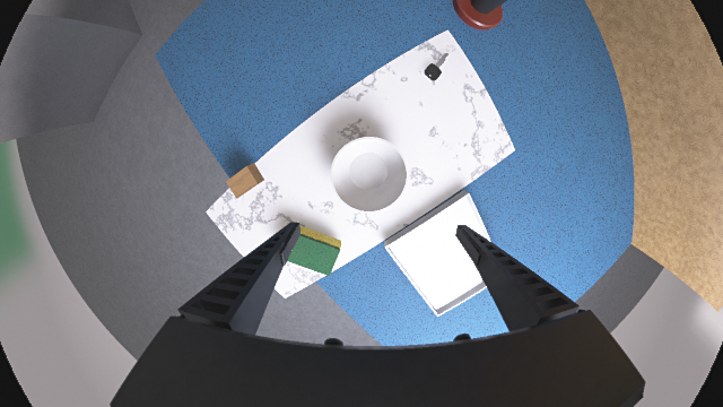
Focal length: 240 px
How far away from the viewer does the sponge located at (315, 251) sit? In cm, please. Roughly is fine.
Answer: 38 cm
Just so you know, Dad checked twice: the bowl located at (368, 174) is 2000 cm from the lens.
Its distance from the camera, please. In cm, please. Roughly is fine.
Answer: 2000 cm can't be right. It looks like about 37 cm.
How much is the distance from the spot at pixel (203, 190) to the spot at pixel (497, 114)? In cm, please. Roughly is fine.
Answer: 136 cm
